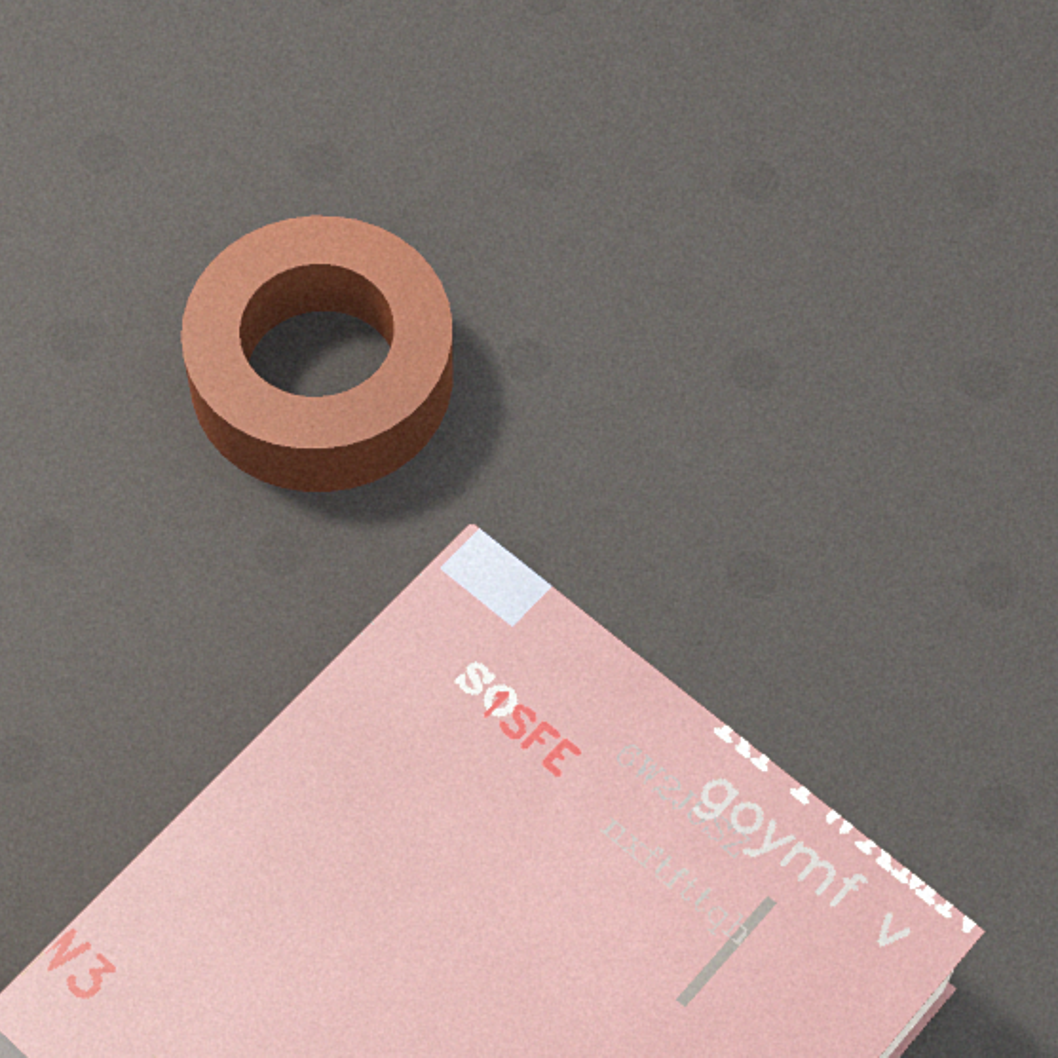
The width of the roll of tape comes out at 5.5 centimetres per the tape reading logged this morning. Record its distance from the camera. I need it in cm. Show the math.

Real size = 5.5 cm, as given
Opposite edges: (186, 359), (451, 348)
Size in the image = √((451 - 186)² + (359 - 348)²) = 265 px
Focal length ≈ 2750 px
Distance from the camera = focal length × real size / size in the image = 2750 × 5.5 / 265 = 57.1 cm
